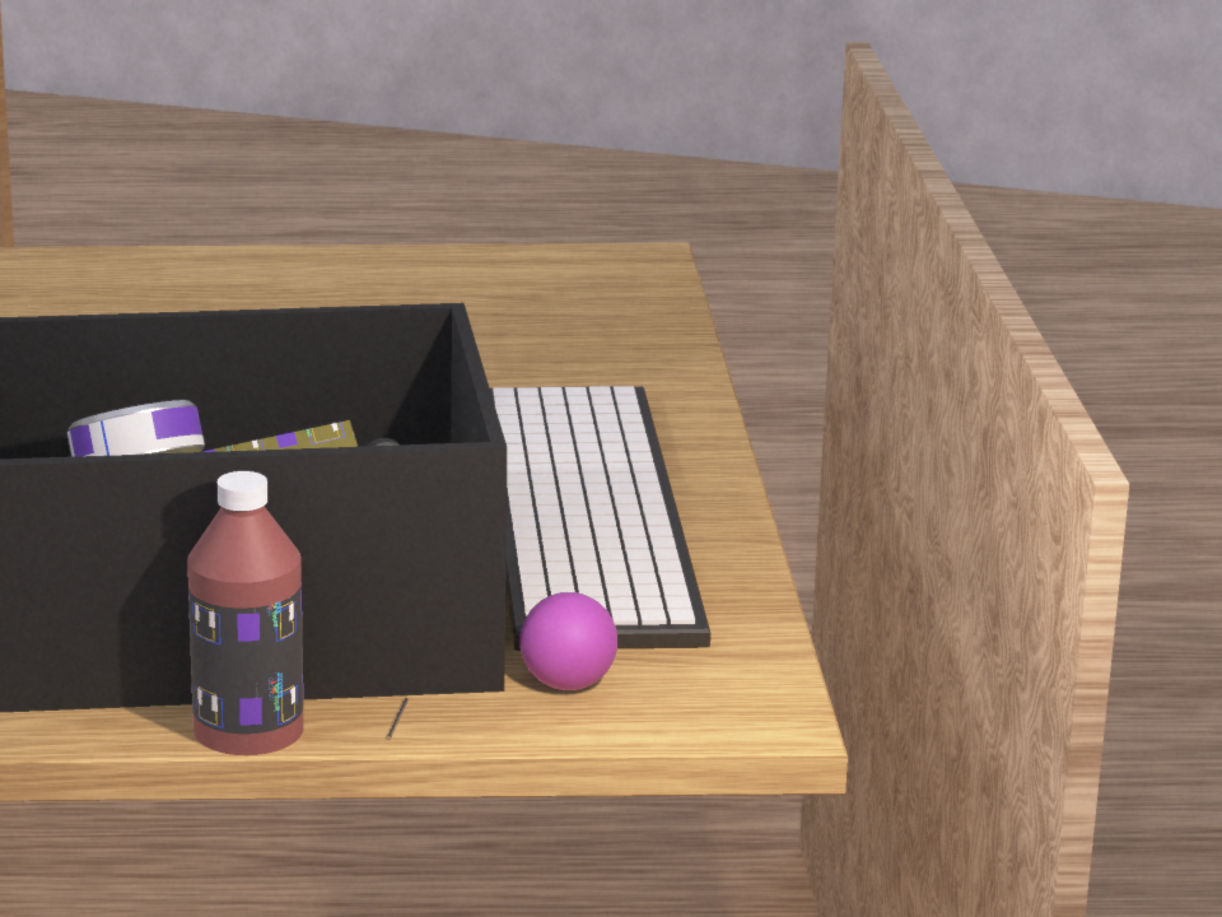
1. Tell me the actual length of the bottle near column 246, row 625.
18 centimetres.
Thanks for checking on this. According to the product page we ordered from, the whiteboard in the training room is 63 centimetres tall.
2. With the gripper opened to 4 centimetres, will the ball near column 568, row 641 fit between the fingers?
No.
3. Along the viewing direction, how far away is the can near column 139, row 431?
188 centimetres.
